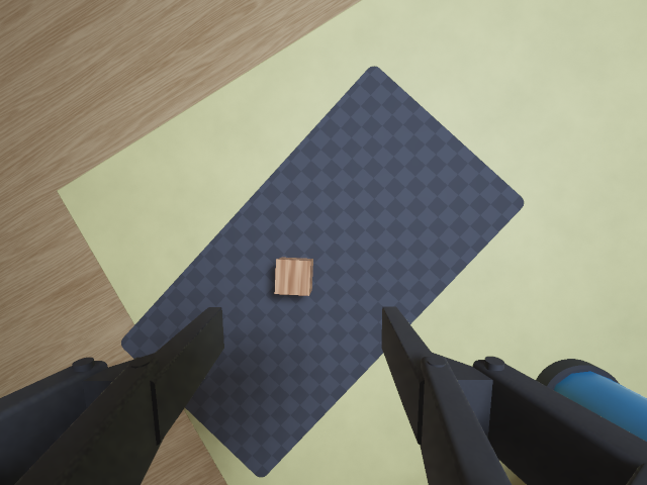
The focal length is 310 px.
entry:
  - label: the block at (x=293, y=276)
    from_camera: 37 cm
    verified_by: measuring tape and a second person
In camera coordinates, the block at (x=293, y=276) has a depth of 37 cm.
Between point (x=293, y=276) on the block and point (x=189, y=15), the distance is 167.5 cm.
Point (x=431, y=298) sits 40.5 cm from the camera.
